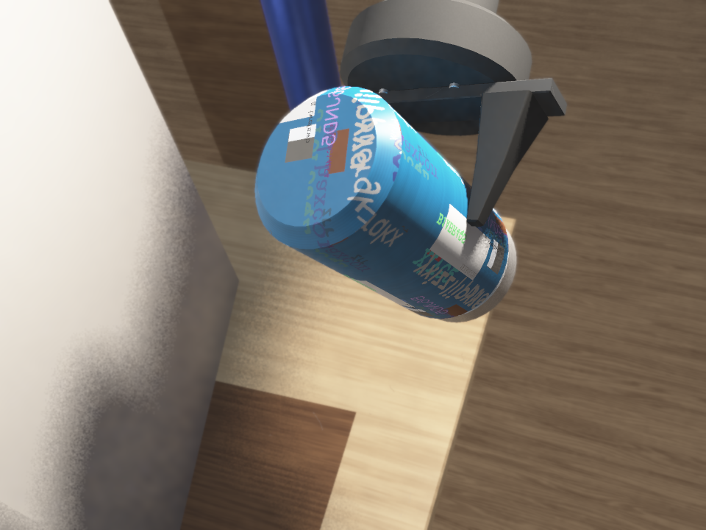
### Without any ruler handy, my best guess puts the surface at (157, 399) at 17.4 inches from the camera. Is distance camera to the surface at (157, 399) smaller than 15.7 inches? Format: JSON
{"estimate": false}

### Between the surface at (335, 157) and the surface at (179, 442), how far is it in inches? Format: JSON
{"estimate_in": 17}

